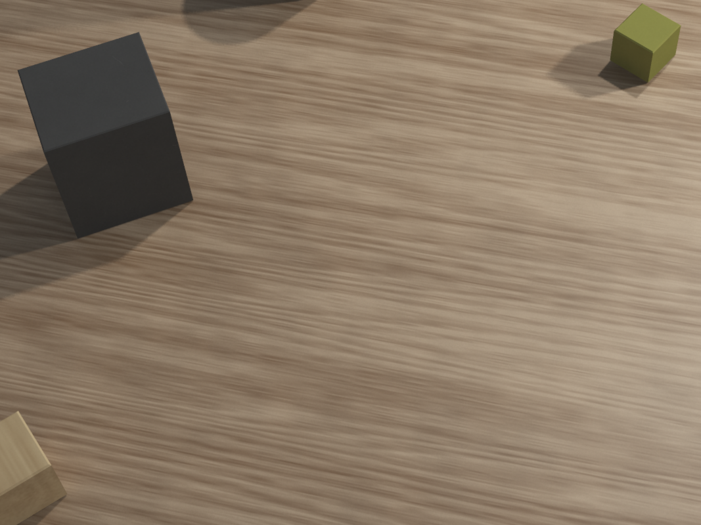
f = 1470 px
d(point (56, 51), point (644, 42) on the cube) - 0.42 metres.
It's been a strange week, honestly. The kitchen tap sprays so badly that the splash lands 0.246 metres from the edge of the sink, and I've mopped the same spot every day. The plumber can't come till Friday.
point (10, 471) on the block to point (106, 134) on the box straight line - 0.213 metres.
